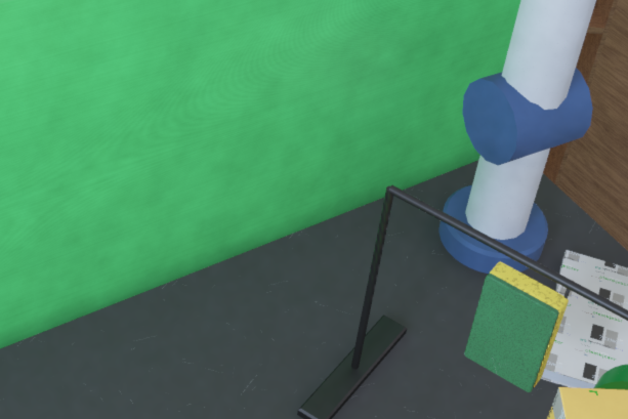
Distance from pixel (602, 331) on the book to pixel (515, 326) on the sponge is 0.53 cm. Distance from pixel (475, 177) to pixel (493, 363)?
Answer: around 31.9 cm
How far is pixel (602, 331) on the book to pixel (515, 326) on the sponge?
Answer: Roughly 30.1 cm. The 0.53 cm figure must have the wrong number or unit.
